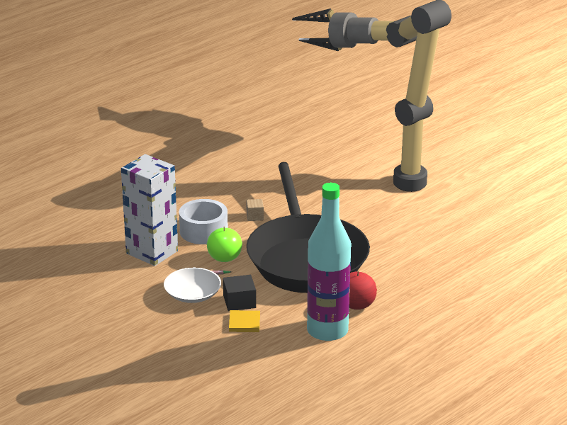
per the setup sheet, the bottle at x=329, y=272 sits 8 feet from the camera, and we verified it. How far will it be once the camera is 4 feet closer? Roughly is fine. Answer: That comes to 4 feet.
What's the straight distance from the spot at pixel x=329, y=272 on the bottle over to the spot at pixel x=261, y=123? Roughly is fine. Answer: Straight line: 3 feet.
